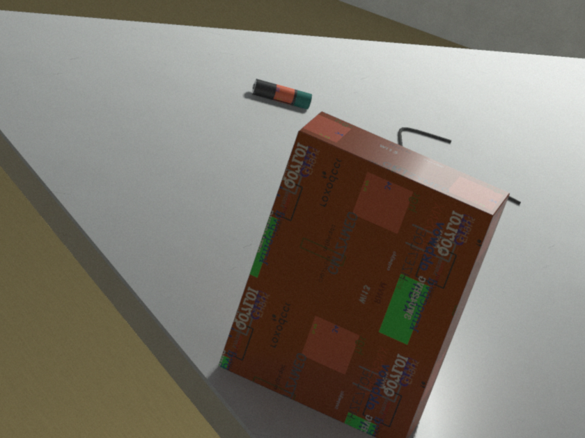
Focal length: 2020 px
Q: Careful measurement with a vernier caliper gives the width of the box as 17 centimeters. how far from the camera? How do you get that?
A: True size ≈ 17.0 cm (your figure)
Opposite edges: (261, 240), (459, 318)
Size in the image = √((459 − 261)² + (318 − 240)²) = 213 px
Distance from the camera = focal length × true size / size in the image = 2020 × 17.0 / 213 = 161.2 cm
